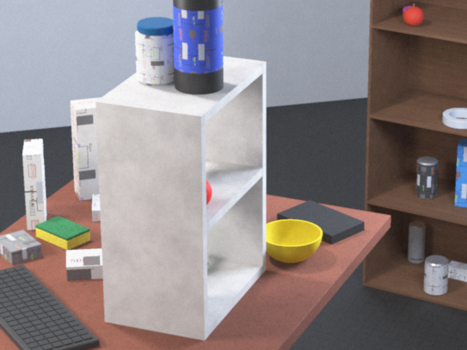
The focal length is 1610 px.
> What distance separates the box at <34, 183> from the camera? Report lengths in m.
3.32m, roughly.
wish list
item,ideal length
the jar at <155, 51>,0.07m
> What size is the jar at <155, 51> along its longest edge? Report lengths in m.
Looks like 0.12m.
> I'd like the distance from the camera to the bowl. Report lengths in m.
3.29m or so.
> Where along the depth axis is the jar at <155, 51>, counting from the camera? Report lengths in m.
Roughly 2.87m from the viewpoint.
